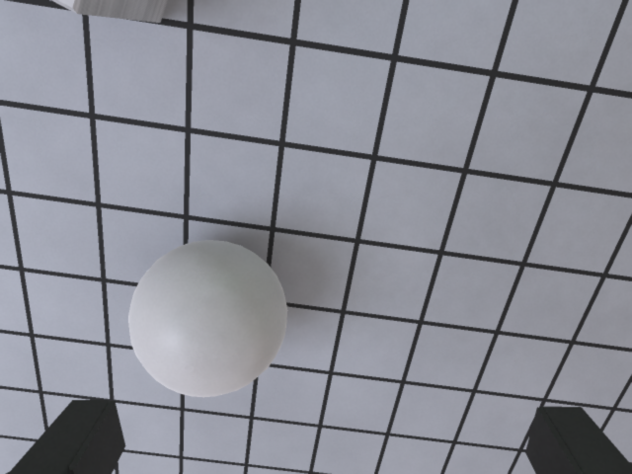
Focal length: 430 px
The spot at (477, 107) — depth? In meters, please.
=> 0.156m.
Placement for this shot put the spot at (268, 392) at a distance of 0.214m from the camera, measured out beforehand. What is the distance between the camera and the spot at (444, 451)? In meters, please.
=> Depth: 0.228m.
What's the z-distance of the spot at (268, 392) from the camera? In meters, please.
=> I'll go with the given 0.214m.
